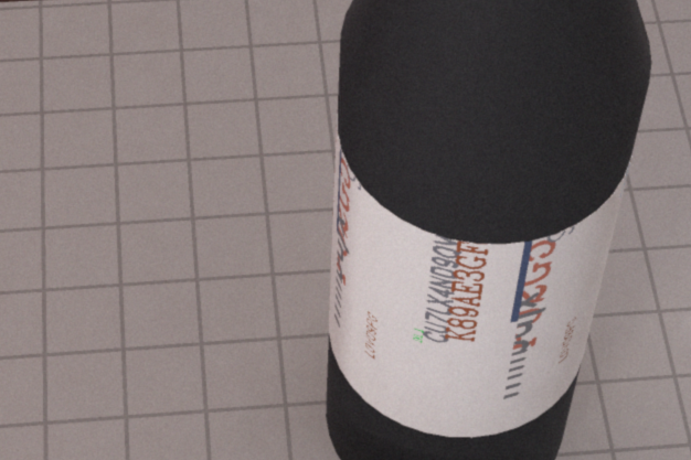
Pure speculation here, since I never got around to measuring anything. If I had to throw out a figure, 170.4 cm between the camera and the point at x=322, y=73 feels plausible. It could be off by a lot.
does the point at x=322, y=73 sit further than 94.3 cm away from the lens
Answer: Nope.
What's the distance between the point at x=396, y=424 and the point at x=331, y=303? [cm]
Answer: It's about 3.1 cm.
